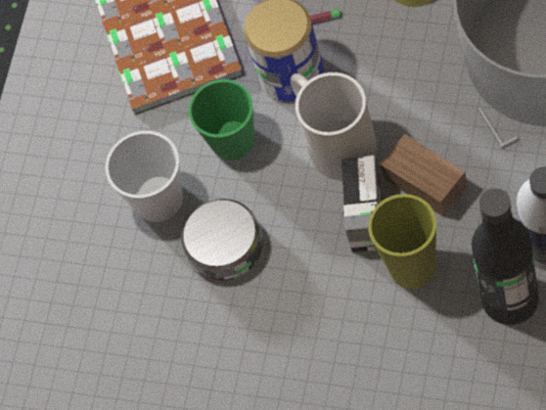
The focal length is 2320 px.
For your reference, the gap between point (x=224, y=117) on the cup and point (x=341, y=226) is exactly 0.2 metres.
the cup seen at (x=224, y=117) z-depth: 2.7 metres
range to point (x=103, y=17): 2.8 metres
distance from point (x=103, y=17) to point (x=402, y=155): 0.4 metres
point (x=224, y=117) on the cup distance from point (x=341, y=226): 0.2 metres
